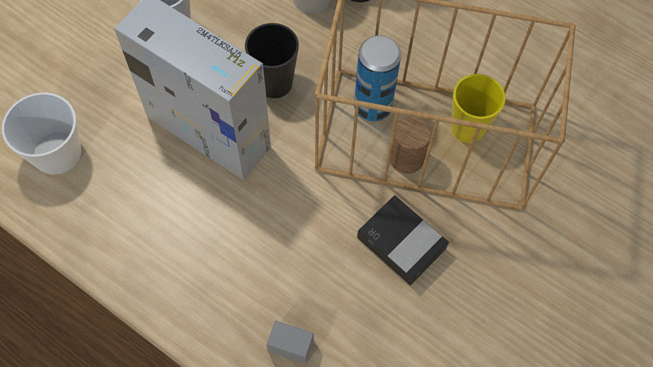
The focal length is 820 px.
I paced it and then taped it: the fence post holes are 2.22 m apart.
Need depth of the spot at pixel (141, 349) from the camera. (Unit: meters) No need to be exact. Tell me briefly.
Estimated at 1.83 m.
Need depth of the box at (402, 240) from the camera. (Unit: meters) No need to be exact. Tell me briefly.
About 1.02 m from the camera.
